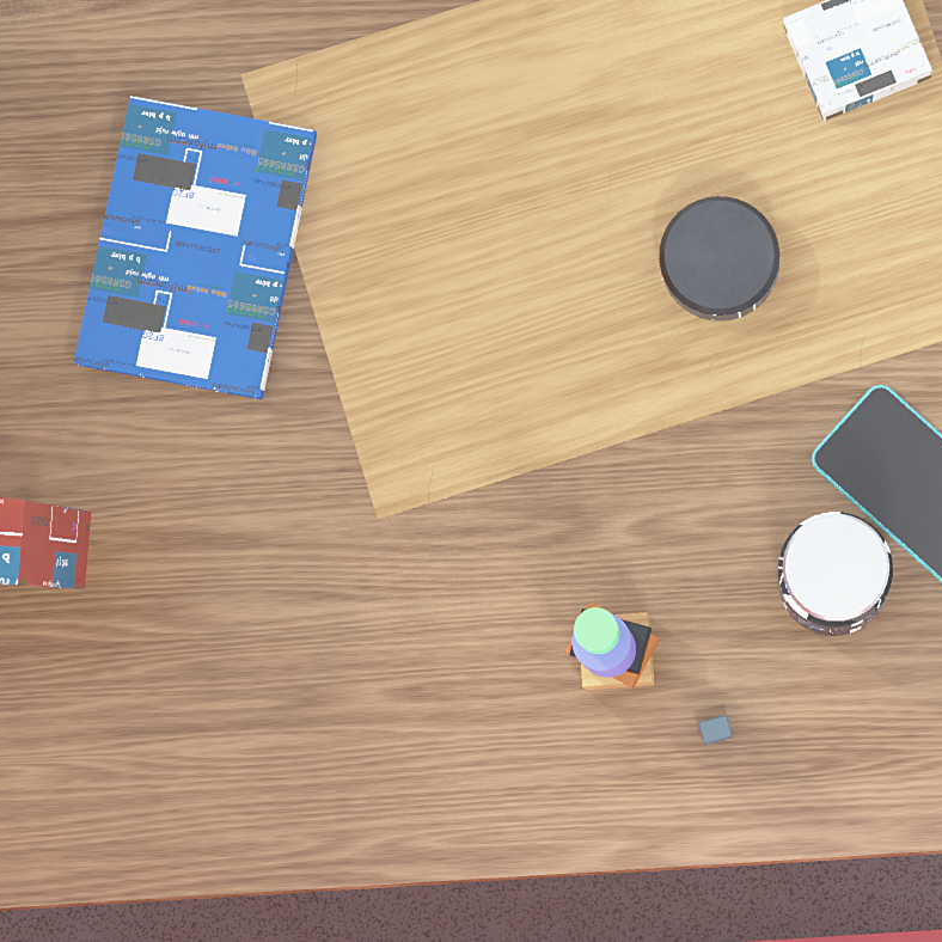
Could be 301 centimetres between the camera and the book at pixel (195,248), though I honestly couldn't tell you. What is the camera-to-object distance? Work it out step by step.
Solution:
Actual span ≈ 13.5 cm
Endpoints: (102, 228), (288, 266)
Span in pixels = √((288 - 102)² + (266 - 228)²) = 190 px
Focal length ≈ 3520 px
Distance = focal length × actual span / span in pixels = 3520 × 13.5 / 190 = 250.1 cm
